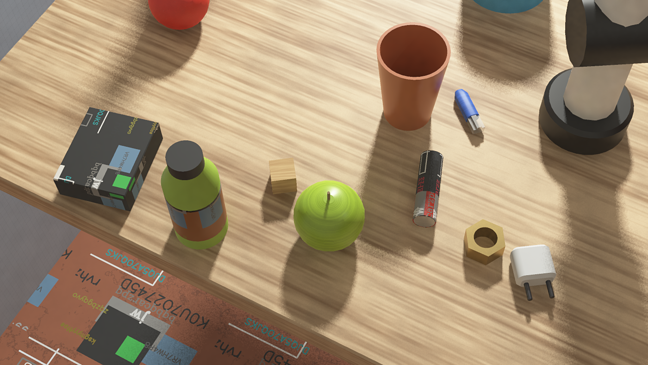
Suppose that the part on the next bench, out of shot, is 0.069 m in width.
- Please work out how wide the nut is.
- 0.036 m
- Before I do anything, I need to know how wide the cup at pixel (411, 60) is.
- 0.06 m
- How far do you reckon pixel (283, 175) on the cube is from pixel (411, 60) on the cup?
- 0.165 m
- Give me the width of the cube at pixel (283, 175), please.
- 0.022 m
